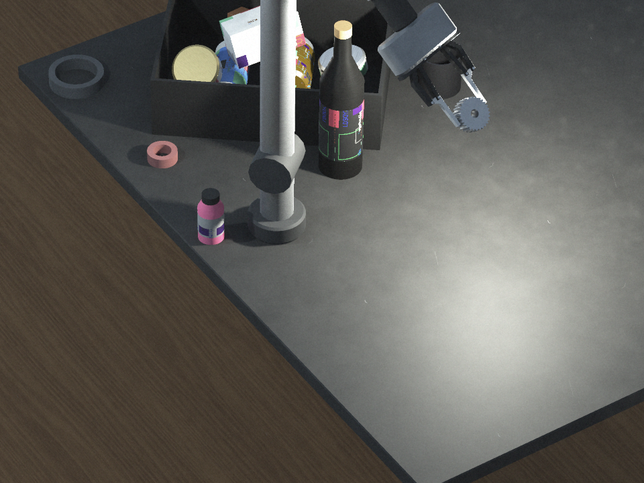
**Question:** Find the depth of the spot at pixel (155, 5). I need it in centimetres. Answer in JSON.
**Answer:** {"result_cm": 734}

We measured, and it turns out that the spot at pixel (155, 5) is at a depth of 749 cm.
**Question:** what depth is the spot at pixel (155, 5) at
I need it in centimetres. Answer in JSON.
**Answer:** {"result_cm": 749}

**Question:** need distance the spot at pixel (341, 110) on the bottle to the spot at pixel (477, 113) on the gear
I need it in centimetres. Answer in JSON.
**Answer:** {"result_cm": 36}

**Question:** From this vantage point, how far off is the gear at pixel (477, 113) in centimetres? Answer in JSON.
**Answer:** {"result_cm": 510}

